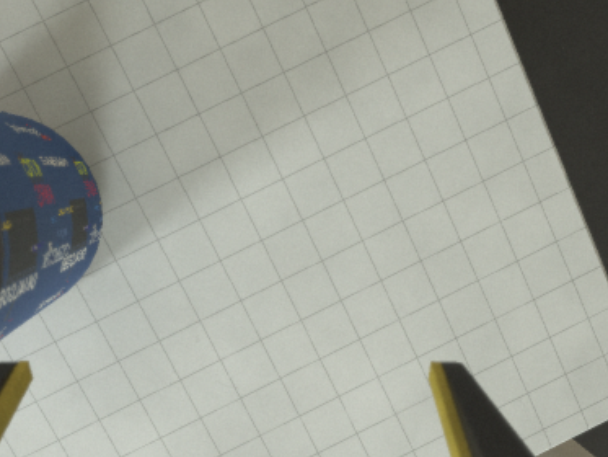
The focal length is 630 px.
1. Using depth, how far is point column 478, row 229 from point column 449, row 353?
5.2 cm
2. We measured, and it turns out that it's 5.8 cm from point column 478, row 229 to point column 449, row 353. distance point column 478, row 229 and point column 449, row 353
5.8 cm
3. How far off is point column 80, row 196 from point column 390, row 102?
13.4 cm
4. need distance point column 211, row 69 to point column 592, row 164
122 cm
